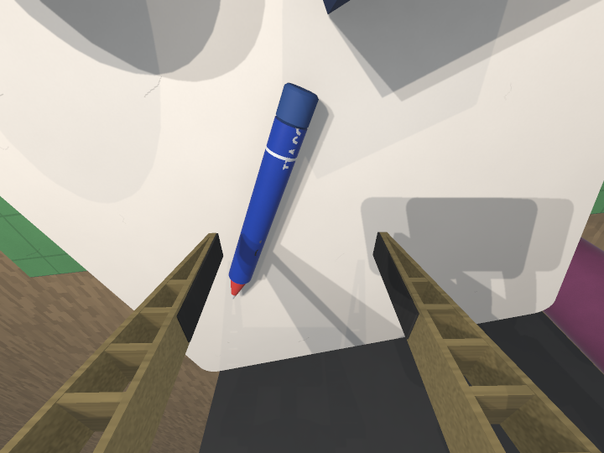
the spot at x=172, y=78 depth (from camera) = 3.5 inches.
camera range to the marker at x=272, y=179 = 3.9 inches.
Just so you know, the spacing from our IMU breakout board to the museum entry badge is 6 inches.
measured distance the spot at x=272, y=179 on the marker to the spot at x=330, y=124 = 1.3 inches.
